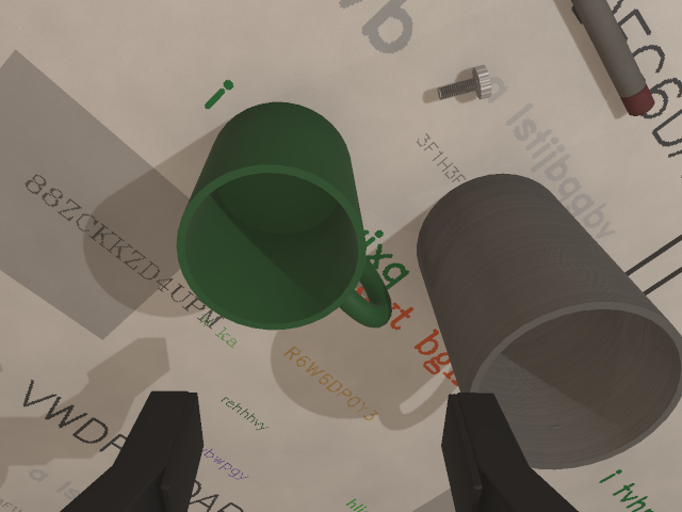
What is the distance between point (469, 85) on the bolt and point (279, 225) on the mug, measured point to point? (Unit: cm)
11.3 centimeters or so.
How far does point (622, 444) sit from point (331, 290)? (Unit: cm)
Just about 12.8 centimeters.
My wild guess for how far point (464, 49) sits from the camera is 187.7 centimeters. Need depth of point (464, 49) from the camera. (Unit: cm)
I'd say 26.1 centimeters.
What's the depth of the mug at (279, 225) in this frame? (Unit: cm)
Estimated at 29.5 centimeters.
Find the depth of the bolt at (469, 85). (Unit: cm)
Roughly 25.9 centimeters from the viewpoint.
